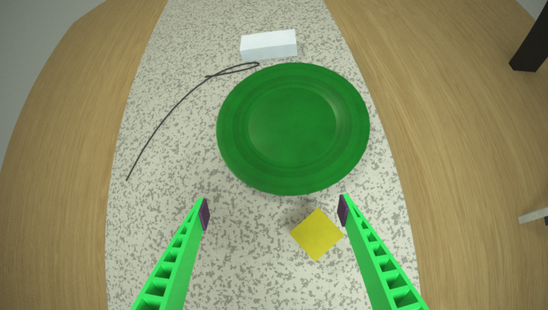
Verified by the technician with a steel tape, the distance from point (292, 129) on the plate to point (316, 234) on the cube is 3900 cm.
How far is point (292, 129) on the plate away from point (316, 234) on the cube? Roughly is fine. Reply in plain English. I think there's been a mix-up: it looks like 18 cm, not 3900 cm.
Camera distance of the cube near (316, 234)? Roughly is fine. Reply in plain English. Approximately 26 cm.
